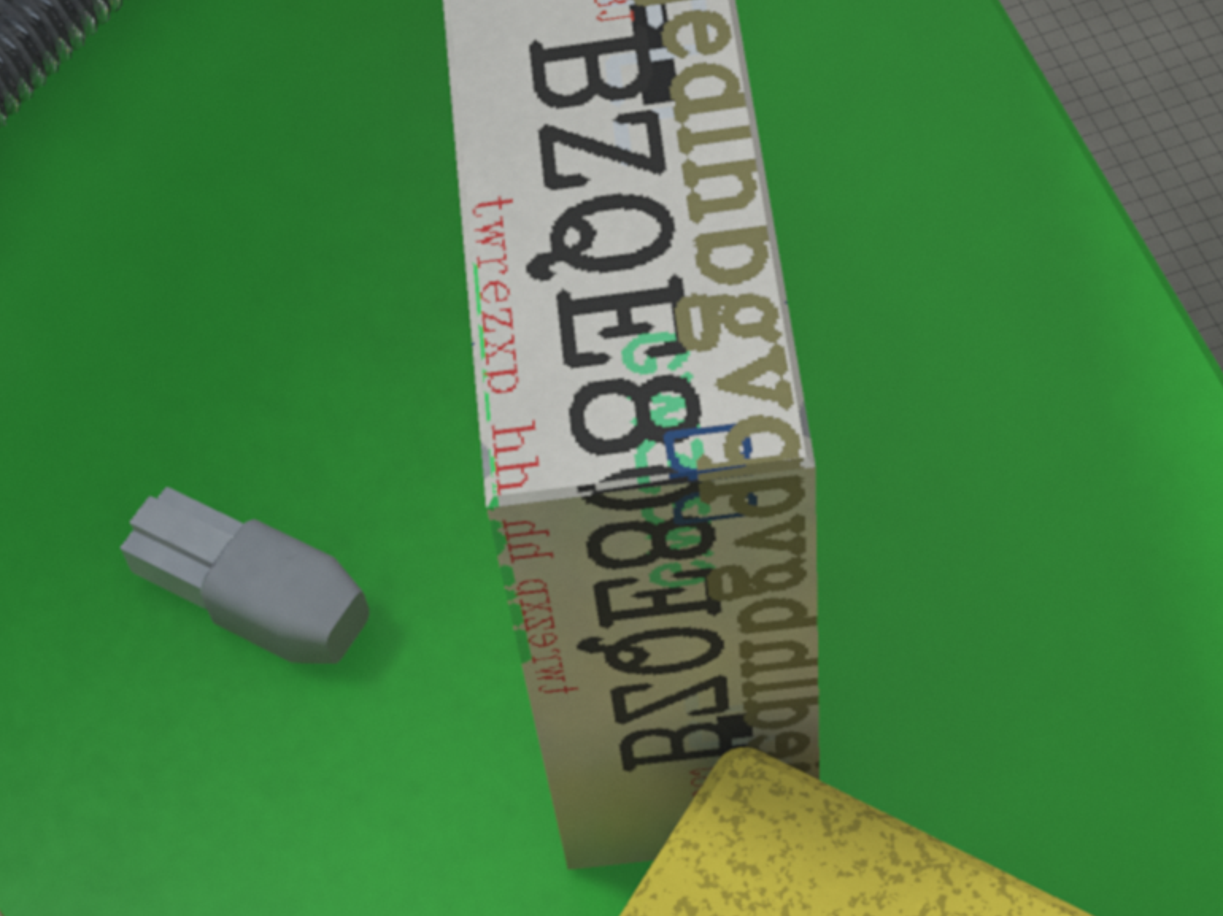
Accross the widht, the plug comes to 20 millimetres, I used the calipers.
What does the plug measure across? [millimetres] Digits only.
20
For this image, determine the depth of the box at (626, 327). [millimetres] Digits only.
333
